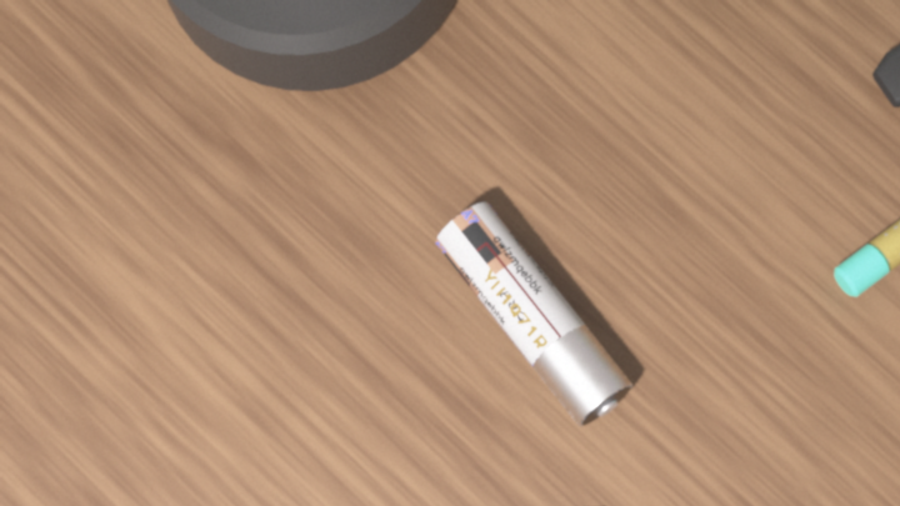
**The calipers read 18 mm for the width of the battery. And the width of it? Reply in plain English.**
It's 18 mm, as stated.

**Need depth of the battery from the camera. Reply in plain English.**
Depth: 513 mm.

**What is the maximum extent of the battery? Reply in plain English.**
It's 67 mm long.

